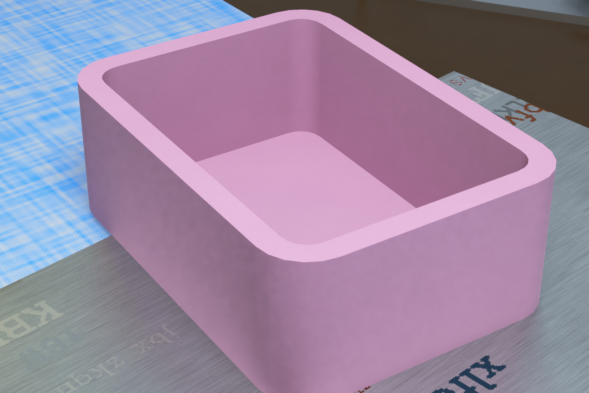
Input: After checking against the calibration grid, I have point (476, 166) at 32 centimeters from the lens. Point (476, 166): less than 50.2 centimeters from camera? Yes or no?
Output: yes
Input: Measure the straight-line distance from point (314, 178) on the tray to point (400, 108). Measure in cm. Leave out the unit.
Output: 3.5
